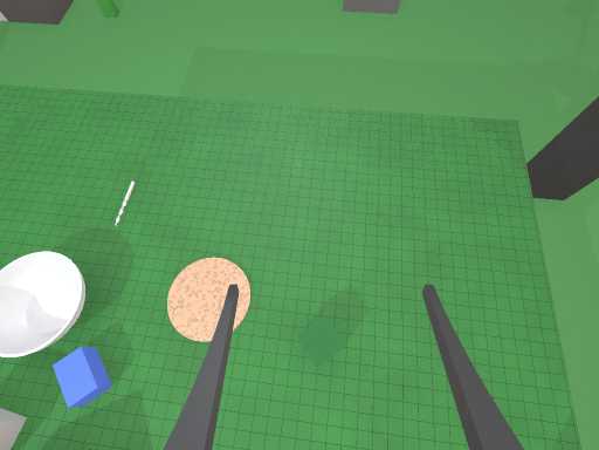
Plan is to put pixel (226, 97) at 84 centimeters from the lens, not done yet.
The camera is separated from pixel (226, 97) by 142 centimeters.
